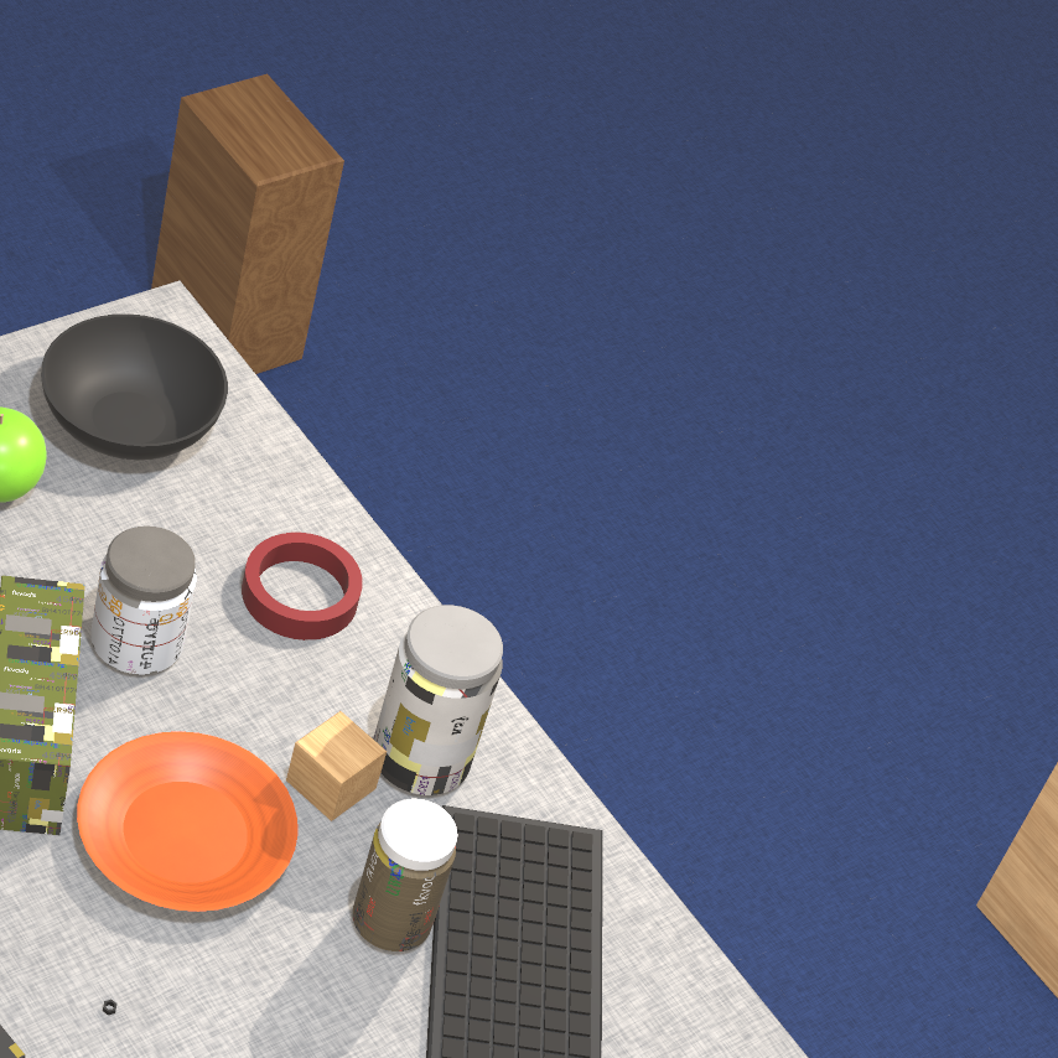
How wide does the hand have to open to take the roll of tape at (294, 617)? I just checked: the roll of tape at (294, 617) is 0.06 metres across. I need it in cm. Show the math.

True size = 6.0 cm (as stated)
There's nothing to calculate: the width is 6.0 cm.
